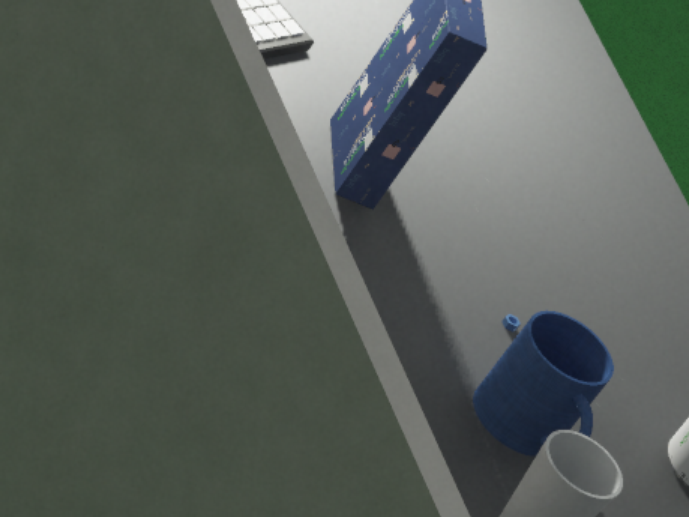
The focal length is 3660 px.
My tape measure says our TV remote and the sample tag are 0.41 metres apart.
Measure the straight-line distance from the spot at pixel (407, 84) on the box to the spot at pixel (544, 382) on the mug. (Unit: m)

0.29 metres.

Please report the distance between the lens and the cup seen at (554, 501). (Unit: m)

2.79 metres.

